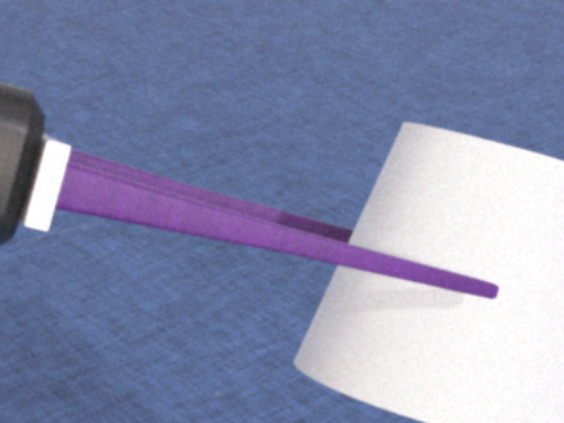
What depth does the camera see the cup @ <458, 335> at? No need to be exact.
roughly 15 inches
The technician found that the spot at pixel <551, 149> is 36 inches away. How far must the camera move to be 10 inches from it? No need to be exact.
26 inches
